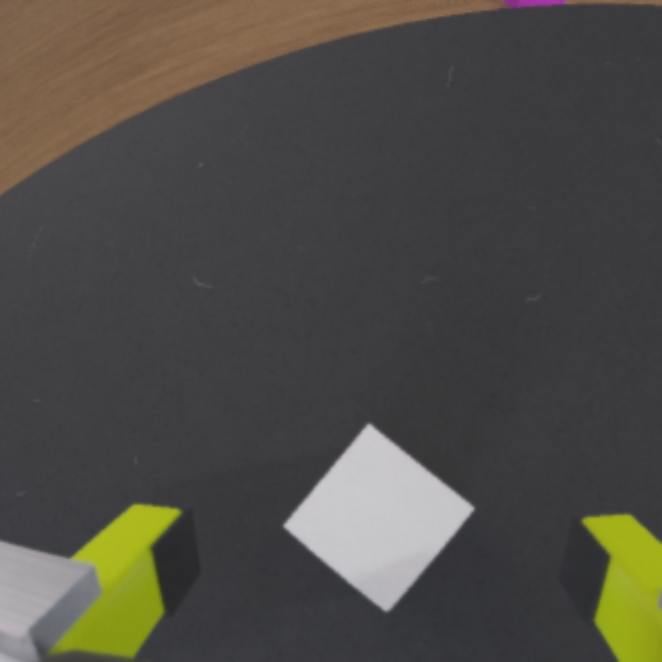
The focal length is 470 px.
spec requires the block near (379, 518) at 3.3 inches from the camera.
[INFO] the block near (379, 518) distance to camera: 4 inches
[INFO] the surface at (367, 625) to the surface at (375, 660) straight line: 0.5 inches
